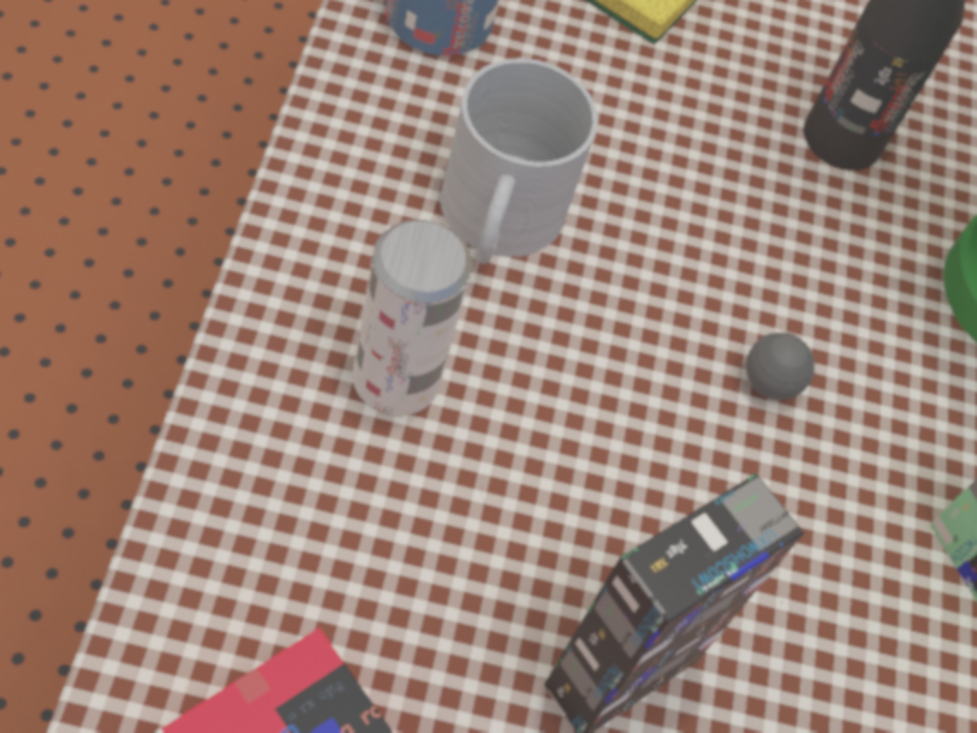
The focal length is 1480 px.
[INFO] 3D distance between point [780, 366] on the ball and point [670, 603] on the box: 28.4 cm
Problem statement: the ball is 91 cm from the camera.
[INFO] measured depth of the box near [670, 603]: 65.8 cm
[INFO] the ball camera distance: 91 cm
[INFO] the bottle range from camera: 95.3 cm
